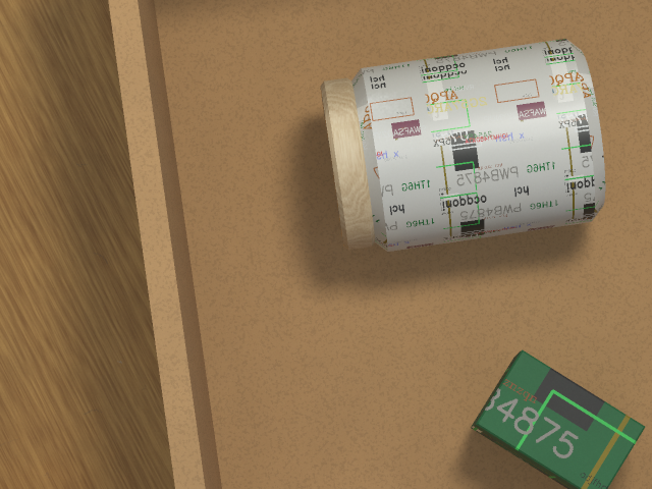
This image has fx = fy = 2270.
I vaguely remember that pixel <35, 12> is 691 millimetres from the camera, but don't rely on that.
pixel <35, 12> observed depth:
1120 millimetres
